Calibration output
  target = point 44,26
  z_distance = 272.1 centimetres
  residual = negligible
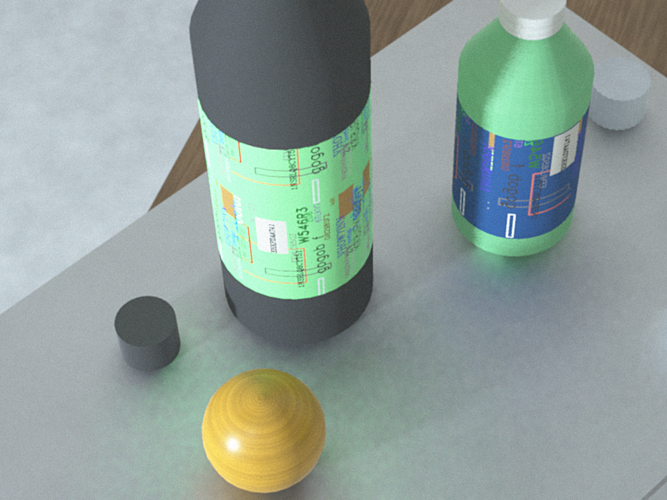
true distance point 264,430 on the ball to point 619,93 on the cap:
28.9 centimetres.
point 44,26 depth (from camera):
272.1 centimetres.
